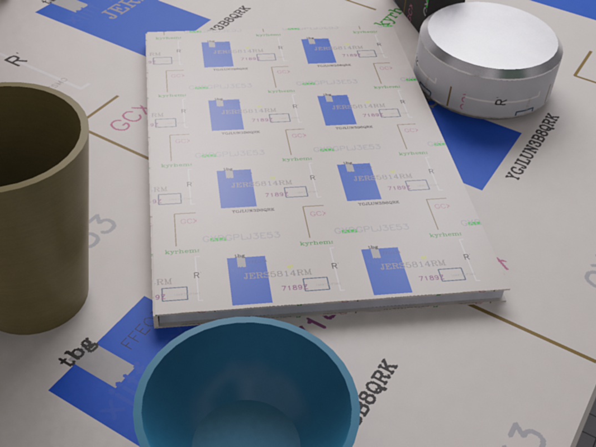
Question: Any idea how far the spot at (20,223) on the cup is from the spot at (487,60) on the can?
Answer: 28.5 cm

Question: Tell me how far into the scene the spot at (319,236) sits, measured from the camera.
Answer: 39.6 cm

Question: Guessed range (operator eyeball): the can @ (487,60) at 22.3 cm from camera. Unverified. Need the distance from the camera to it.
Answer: 47.1 cm

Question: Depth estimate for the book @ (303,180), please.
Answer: 42.6 cm

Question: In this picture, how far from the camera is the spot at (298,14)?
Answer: 56.9 cm

